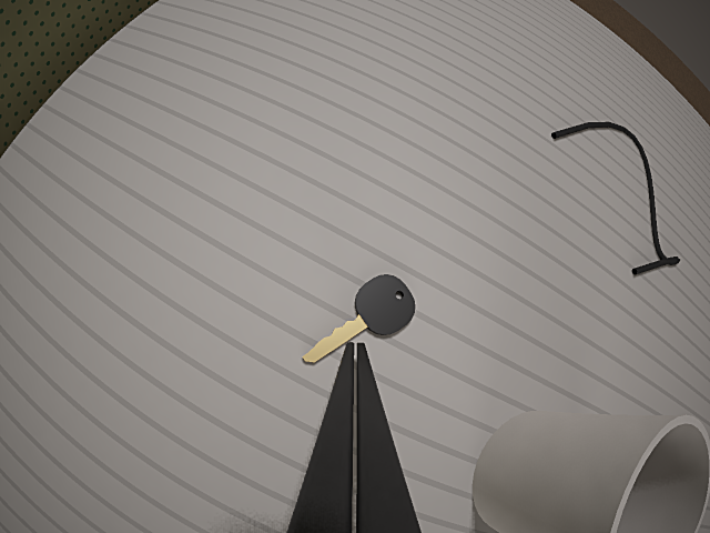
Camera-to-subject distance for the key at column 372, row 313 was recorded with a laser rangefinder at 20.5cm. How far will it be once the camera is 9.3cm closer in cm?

That comes to 11.2cm.

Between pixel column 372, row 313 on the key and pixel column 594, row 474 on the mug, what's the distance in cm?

Straight line: 14.2cm.

